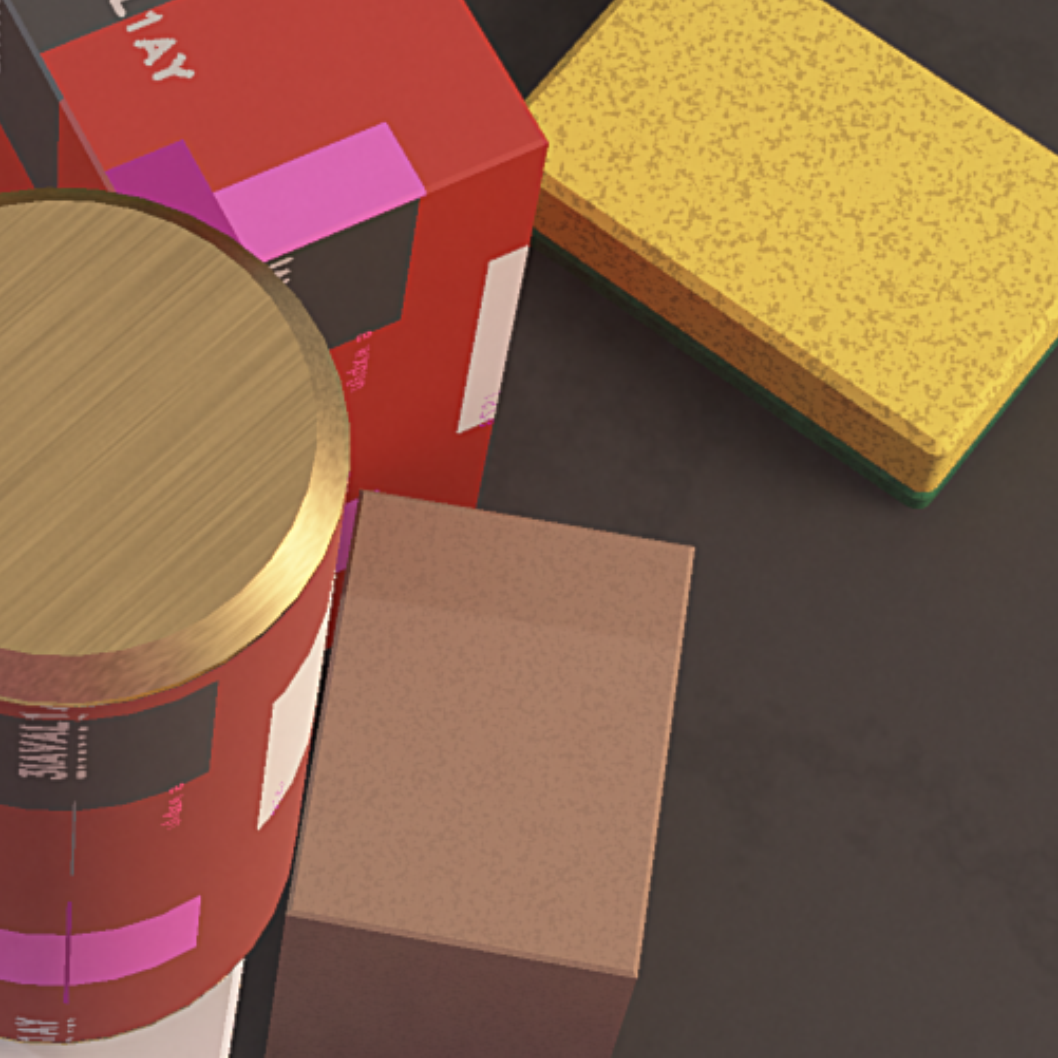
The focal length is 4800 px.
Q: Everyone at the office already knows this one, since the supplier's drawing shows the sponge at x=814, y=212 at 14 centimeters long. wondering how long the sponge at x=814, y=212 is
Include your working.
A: True size = 14.0 cm (given)
There's nothing to calculate: the length is 14.0 cm.
